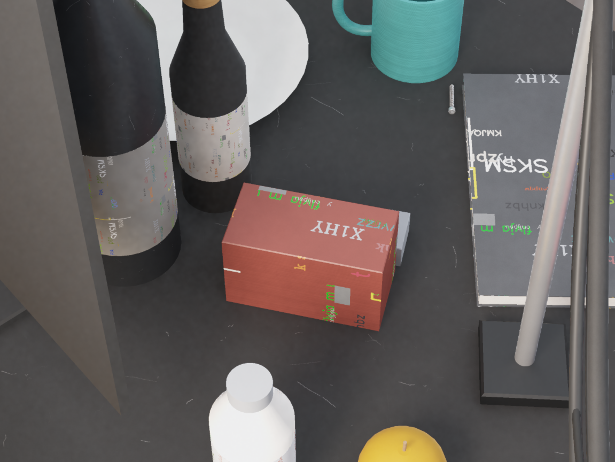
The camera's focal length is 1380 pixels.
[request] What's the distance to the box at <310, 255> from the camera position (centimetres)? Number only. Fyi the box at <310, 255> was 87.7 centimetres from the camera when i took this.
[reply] 87.7
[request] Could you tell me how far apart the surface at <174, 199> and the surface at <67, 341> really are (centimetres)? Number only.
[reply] 18.4
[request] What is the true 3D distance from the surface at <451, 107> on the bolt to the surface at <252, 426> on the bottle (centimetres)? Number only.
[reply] 37.4
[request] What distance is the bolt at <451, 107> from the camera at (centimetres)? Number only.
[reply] 104.1
